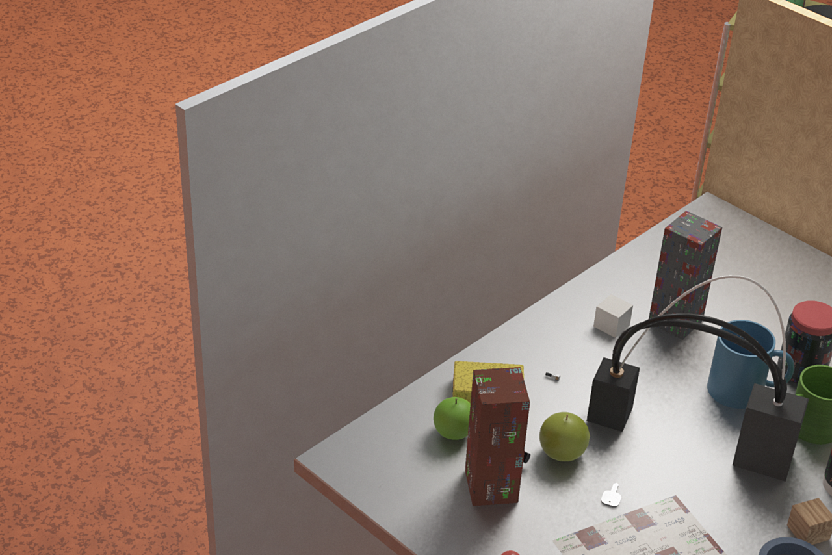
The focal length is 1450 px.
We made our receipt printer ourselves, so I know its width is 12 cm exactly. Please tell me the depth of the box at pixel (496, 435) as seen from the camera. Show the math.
Actual size ~ 8.4 cm
Opposite edges: (468, 434), (525, 439)
Apparent size = sqrt((525 - 468)**2 + (439 - 434)**2) = 57 px
Depth = focal length * actual size / apparent size = 1450 * 8.4 / 57 = 213.7 cm
